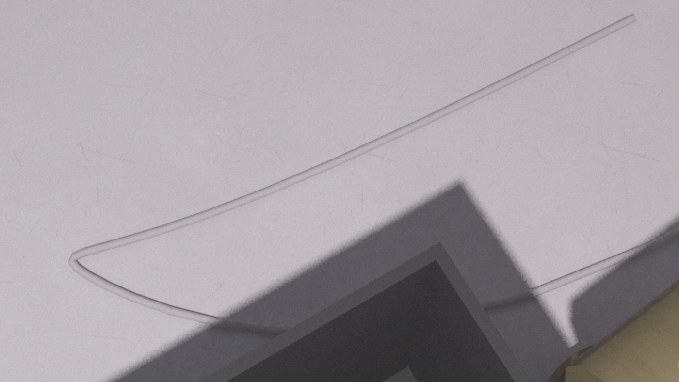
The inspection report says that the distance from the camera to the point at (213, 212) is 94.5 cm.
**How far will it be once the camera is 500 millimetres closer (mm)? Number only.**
445

